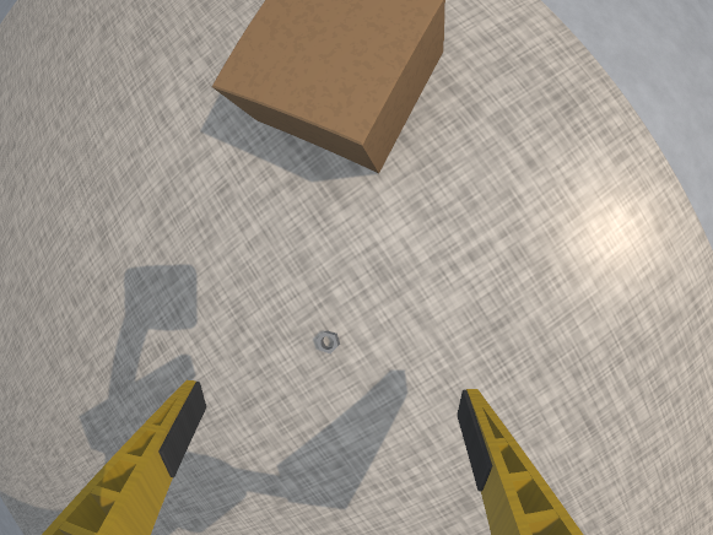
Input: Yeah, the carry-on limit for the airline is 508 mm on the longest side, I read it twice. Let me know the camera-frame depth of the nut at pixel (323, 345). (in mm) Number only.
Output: 183
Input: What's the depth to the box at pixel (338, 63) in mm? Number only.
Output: 131
